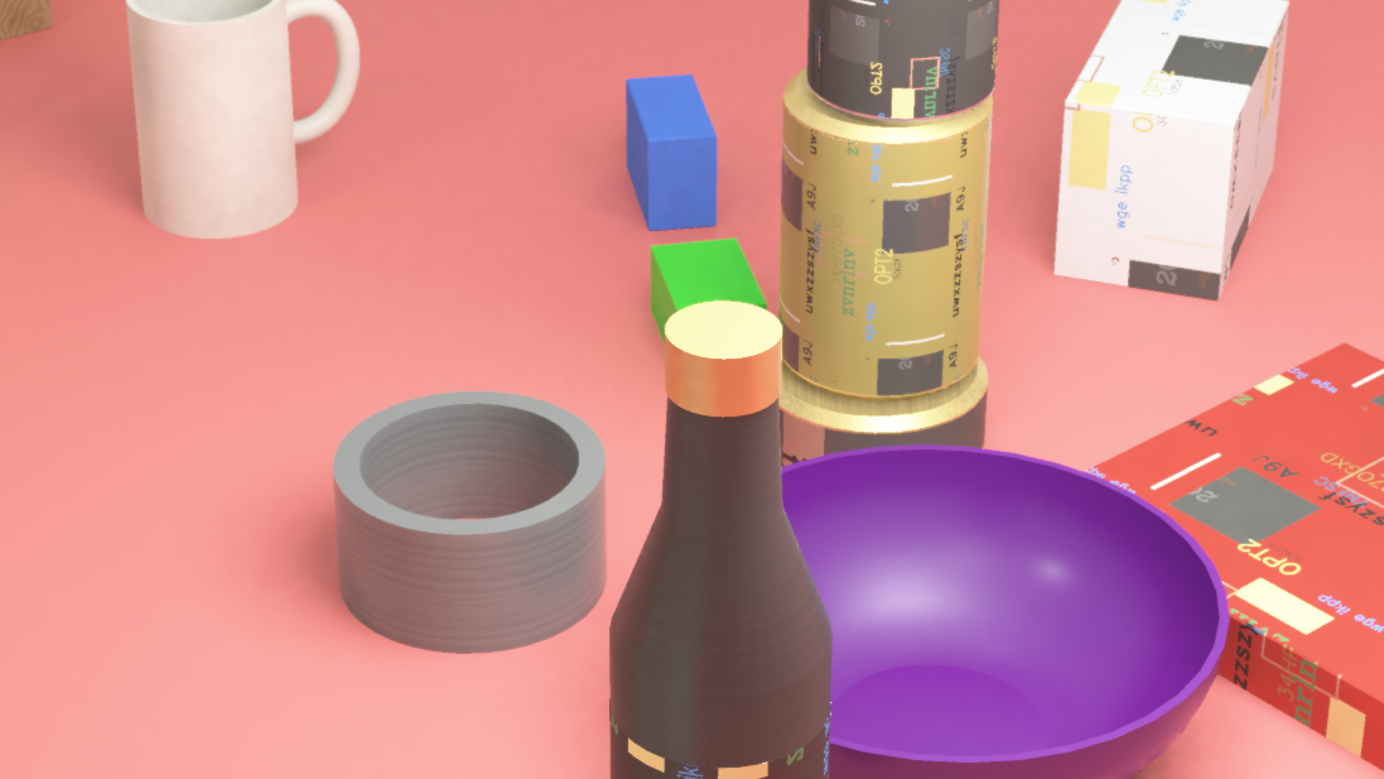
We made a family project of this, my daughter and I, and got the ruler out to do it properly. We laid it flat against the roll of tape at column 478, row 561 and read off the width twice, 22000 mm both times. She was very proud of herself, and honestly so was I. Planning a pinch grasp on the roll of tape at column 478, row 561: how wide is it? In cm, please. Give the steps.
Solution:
22000 mm can't be right, so I'll go by the picture.
Depth ~ 112.5 cm
Edges: (335, 524), (604, 519)
Span in the image = sqrt((604 - 335)**2 + (524 - 519)**2) = 269 px
Focal length ~ 3300 px
Real span = depth * span in the image / focal length = 112.5 * 269 / 3300 = 9.2 cm
